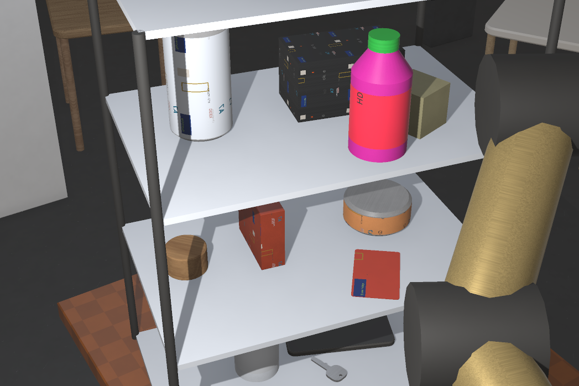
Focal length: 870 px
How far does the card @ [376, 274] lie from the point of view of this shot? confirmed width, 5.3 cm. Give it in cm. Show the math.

Physical span ≈ 5.3 cm (from the question)
Endpoints: (353, 272), (399, 276)
Span in the image = √((399 − 353)² + (276 − 272)²) = 46 px
Depth = focal length × physical span ÷ span in the image = 870 × 5.3 ÷ 46 = 100.2 cm
